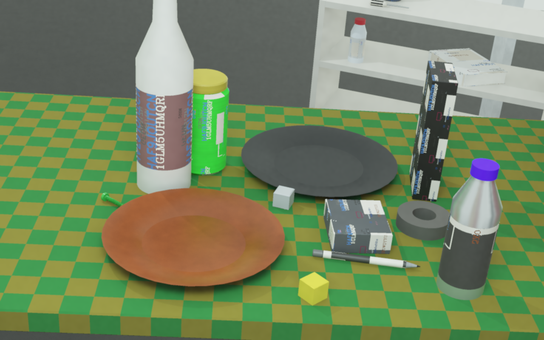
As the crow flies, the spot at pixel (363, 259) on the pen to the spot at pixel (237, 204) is 19.1 cm.
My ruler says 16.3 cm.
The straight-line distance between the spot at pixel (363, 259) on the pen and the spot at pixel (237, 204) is 16.3 cm.
